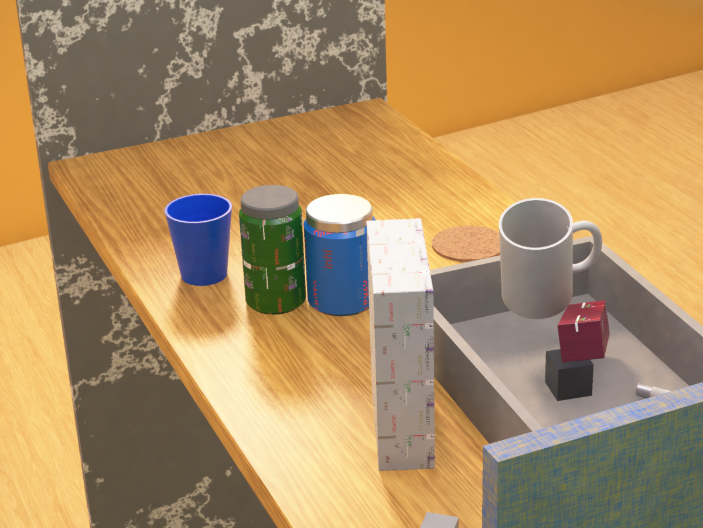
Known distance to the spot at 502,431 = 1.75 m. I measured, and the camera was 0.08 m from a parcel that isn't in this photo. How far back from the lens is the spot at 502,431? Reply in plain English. The depth is 1.75 m.
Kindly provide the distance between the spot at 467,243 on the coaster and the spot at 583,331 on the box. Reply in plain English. It comes to 0.51 m.
